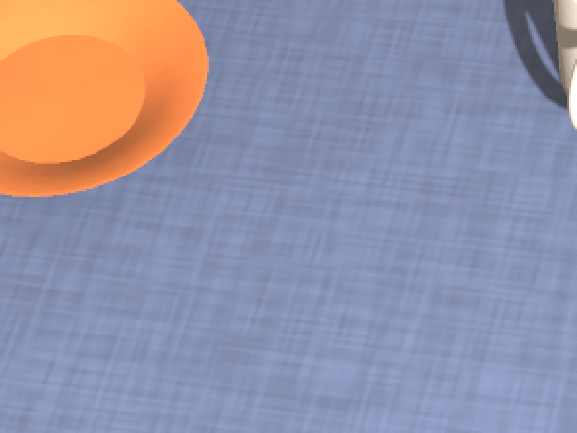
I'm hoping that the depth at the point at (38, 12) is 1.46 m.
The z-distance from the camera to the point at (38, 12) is 2.01 m.
